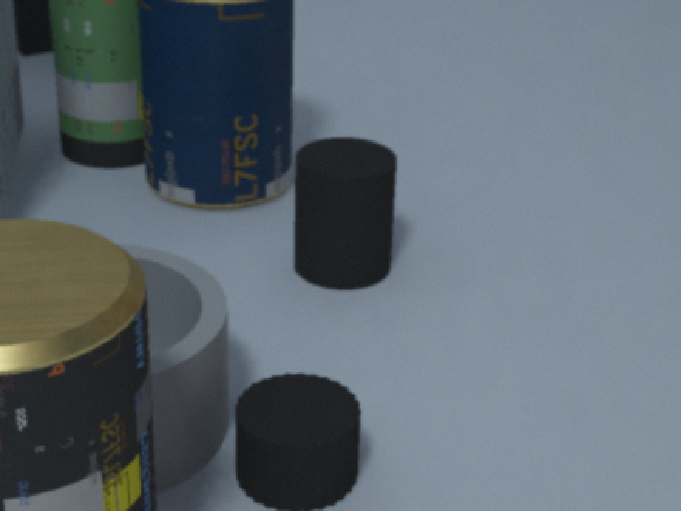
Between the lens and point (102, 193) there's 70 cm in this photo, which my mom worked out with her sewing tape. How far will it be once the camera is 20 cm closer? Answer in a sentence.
That comes to 50 cm.
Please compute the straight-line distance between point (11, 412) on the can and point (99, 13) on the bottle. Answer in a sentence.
It comes to 39.8 cm.
